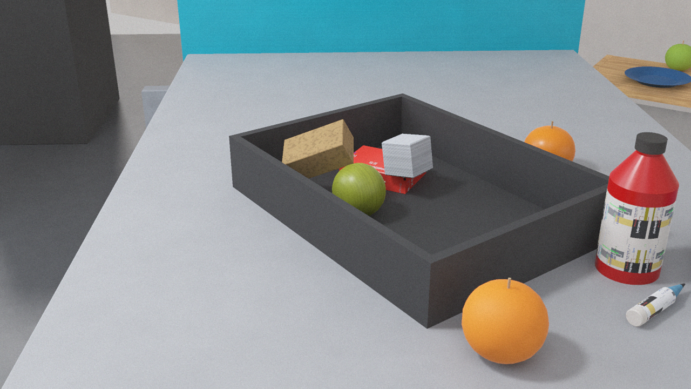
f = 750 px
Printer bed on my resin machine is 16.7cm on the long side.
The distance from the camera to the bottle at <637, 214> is 77cm.
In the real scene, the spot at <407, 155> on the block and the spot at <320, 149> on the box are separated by 11.6cm, point to point.
